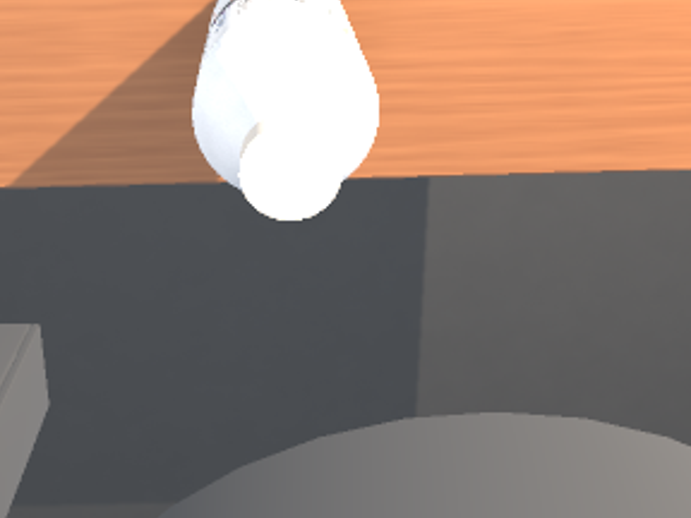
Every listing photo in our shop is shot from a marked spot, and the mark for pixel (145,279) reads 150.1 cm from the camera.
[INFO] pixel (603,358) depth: 166.1 cm
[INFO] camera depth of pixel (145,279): 150.1 cm
